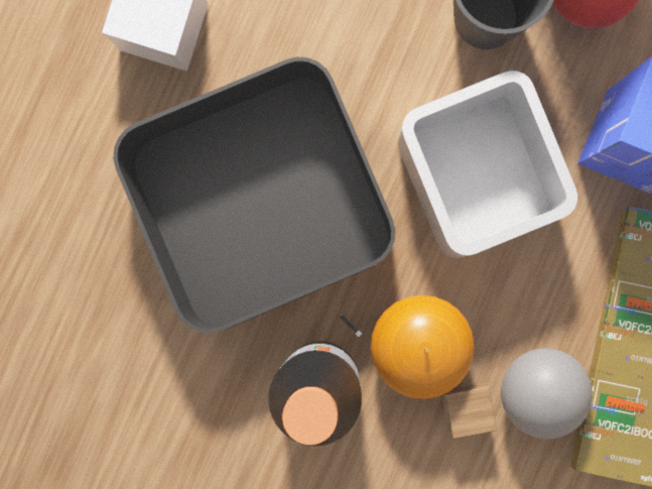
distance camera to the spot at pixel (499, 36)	28.6 inches
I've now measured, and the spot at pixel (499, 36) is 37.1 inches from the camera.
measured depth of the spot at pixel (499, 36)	37.1 inches
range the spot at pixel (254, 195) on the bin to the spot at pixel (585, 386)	14.7 inches
